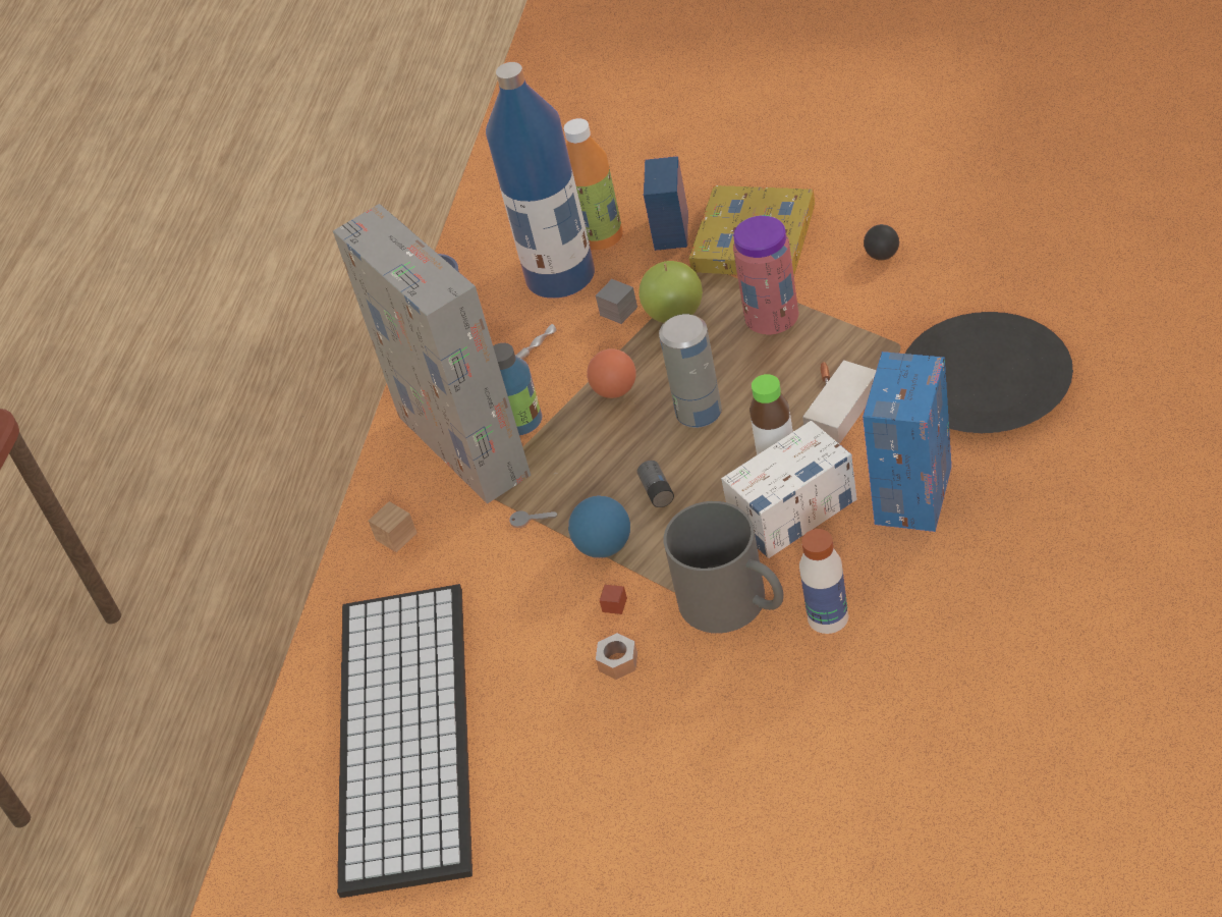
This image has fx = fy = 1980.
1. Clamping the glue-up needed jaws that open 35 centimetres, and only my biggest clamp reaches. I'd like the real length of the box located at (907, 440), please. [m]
close to 0.19m
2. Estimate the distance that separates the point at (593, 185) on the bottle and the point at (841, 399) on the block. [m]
0.44m
